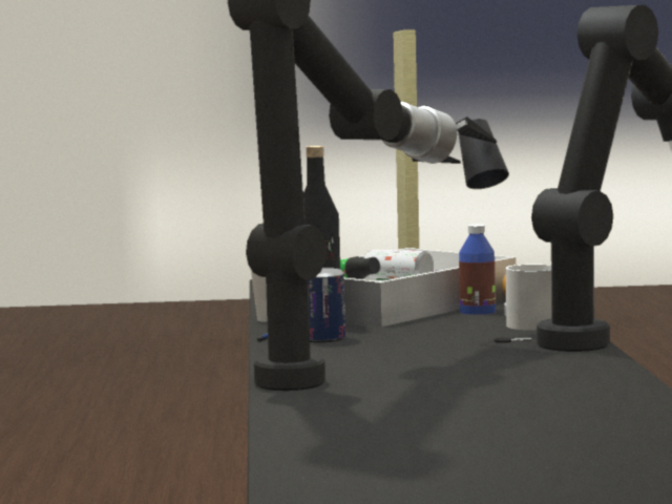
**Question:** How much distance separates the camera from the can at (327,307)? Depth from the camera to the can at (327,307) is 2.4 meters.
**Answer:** 2.4 meters

